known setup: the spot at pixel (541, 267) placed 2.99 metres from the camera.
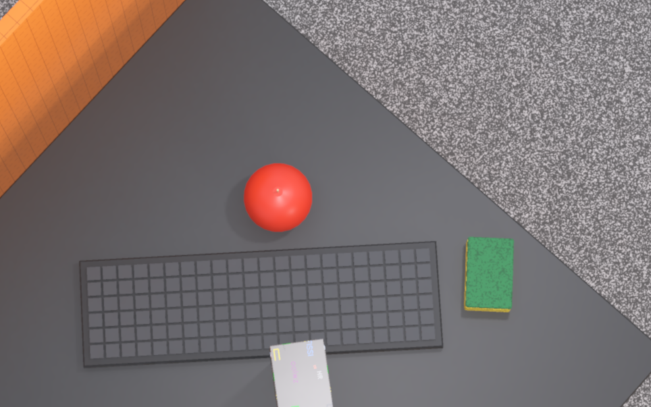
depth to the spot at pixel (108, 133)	3.01 metres
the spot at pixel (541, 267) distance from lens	2.99 metres
